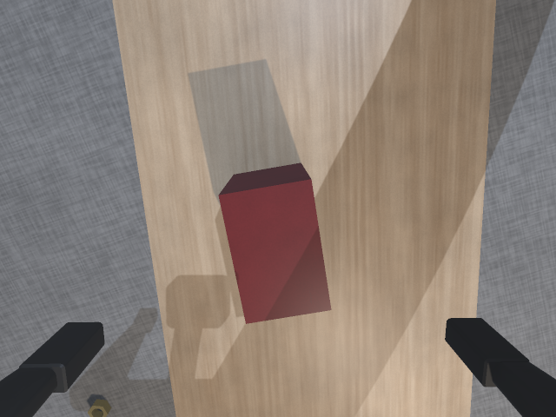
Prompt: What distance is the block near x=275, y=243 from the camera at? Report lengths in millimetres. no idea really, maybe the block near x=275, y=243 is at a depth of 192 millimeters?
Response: 179 millimeters, roughly.

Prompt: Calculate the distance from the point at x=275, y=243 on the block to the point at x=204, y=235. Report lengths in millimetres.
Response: Estimated: 84 millimeters.

